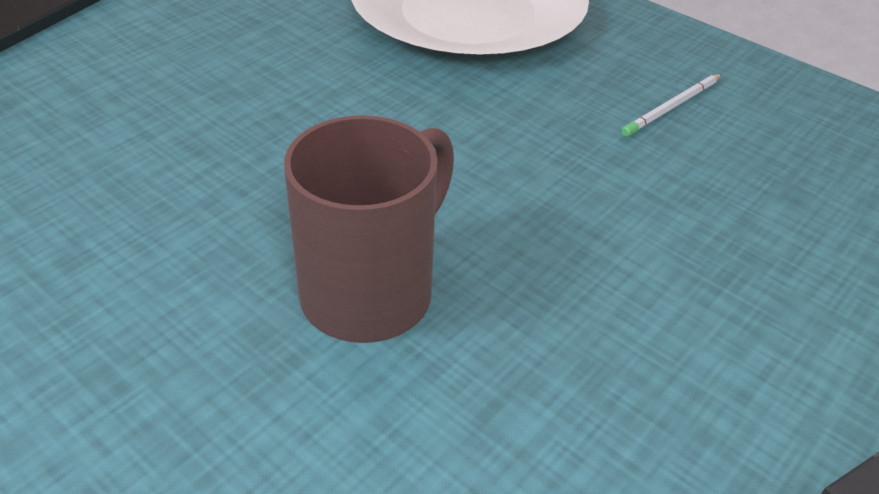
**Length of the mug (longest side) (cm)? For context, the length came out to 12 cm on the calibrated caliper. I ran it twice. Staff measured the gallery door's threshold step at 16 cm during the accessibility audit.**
12

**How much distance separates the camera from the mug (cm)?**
41

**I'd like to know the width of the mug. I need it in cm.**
7.3

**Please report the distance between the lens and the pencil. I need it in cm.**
62.2

